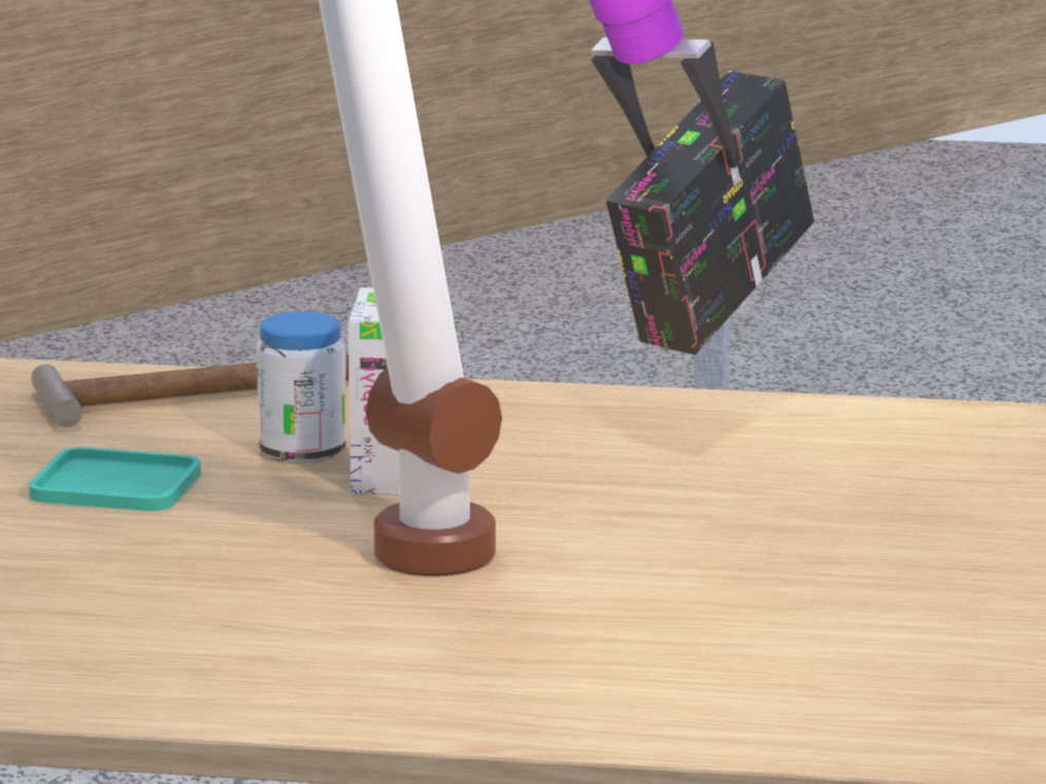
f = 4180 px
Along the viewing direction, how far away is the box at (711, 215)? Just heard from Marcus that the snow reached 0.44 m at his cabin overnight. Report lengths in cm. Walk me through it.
Real span: about 22.0 cm
Endpoints: (630, 299), (792, 120)
Span in pixels = sqrt((792 - 630)^2 + (299 - 120)^2) = 241 px
Depth = focal length * real span / span in pixels = 4180 * 22.0 / 241 = 381.6 cm
